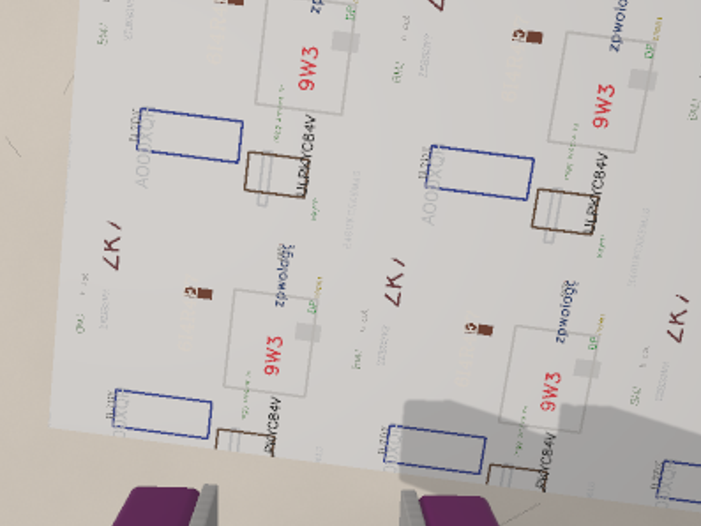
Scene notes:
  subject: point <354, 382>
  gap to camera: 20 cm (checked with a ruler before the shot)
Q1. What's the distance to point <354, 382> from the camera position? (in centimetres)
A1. 20

